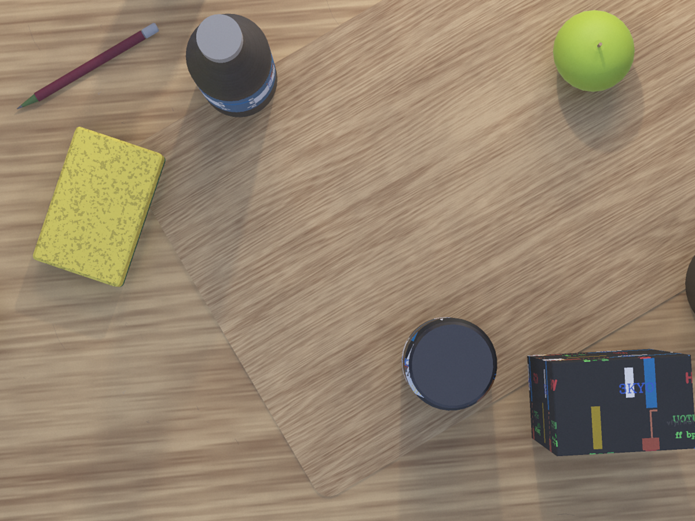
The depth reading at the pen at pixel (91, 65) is 1.45 m.
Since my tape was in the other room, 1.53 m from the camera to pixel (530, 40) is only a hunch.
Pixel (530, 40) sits 1.46 m from the camera.
